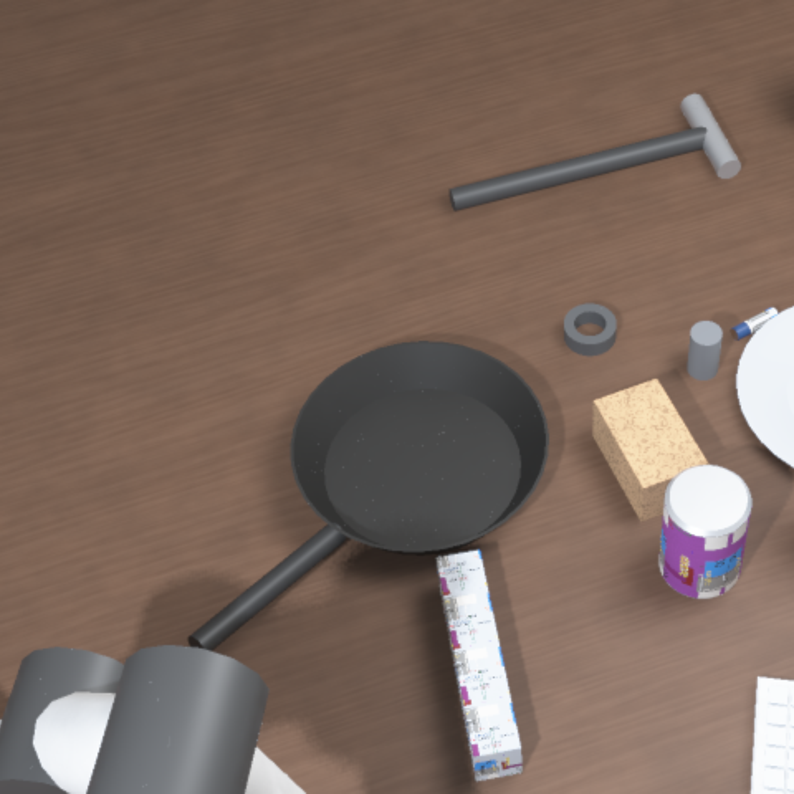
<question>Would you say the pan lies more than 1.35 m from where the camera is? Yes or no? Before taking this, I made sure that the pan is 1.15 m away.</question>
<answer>No</answer>
